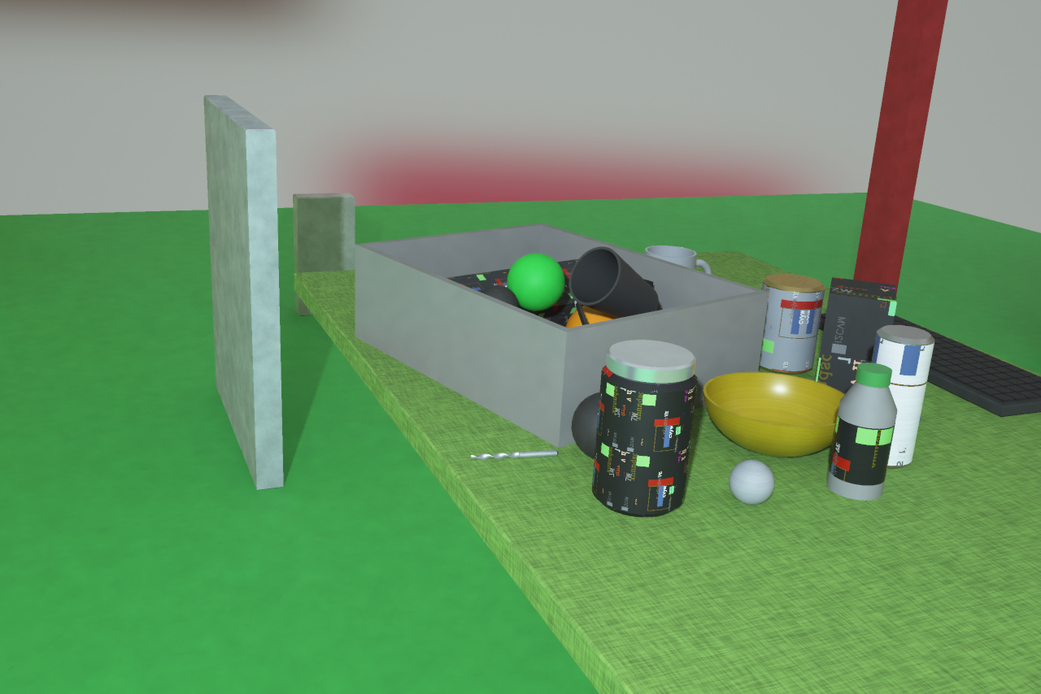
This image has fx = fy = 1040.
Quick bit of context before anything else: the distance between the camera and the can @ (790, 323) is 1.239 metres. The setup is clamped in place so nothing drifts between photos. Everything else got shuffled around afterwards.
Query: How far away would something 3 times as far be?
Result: Going by the figure you gave, it's 3.717 metres.
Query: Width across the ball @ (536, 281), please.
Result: 0.06 metres wide.
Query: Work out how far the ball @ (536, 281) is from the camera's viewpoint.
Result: Depth: 1.156 metres.
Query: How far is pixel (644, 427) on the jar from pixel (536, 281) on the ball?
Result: 0.34 metres
